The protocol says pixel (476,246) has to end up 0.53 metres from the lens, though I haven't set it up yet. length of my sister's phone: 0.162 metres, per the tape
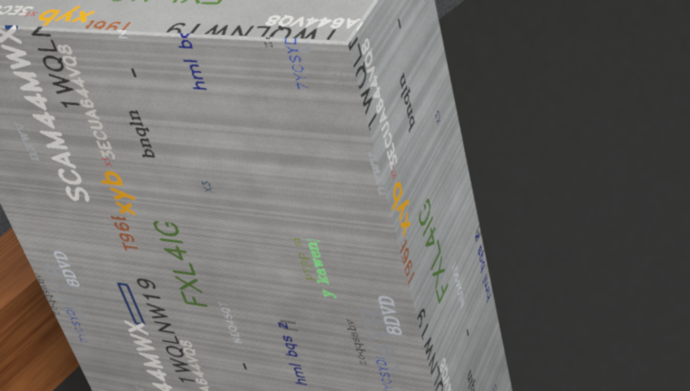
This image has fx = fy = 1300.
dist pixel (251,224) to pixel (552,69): 0.322 metres
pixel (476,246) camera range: 0.457 metres
